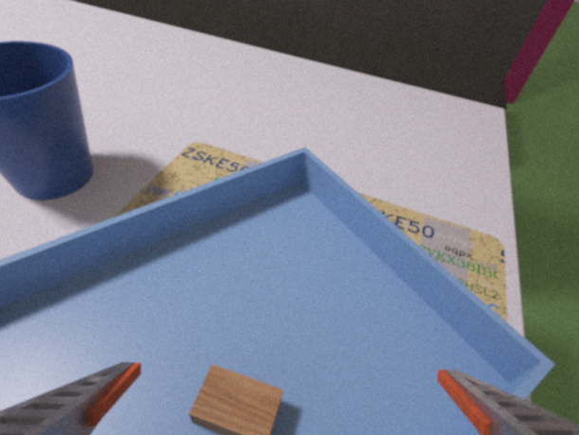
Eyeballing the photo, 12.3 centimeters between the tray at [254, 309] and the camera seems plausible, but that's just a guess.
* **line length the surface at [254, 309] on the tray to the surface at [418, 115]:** 29.8 centimeters
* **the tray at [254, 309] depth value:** 22 centimeters
